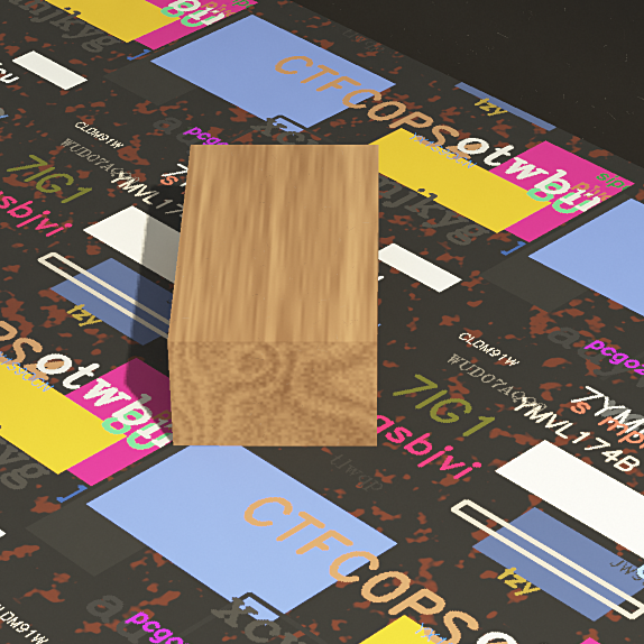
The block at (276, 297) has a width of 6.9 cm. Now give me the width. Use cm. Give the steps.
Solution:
Actual size ≈ 6.9 cm (given)
No estimate is needed, so the answer is 6.9 cm.
